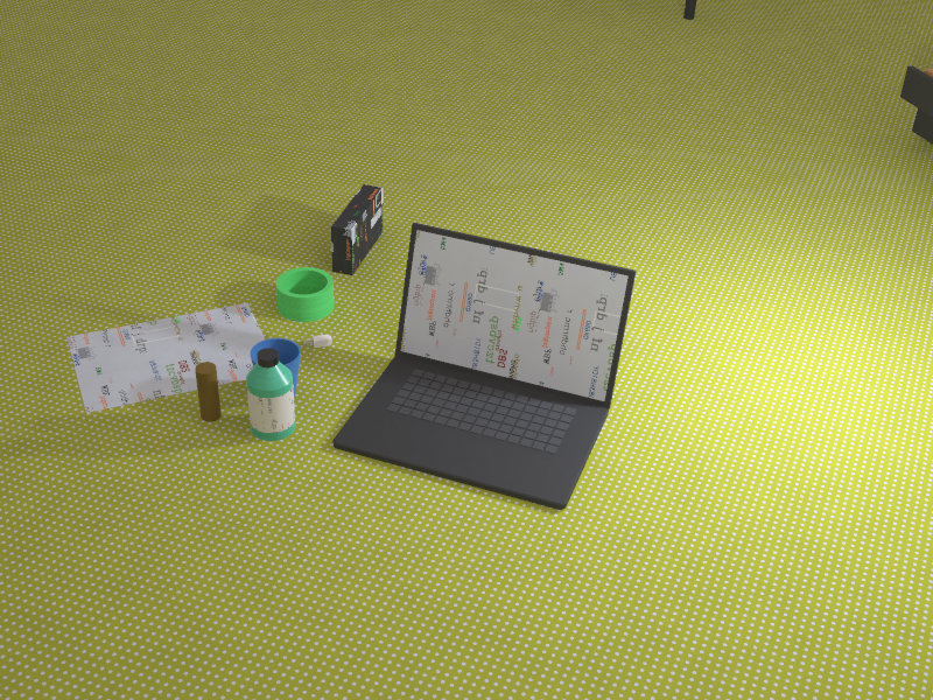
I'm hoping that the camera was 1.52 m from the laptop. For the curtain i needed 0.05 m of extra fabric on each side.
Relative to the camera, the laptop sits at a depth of 1.88 m.
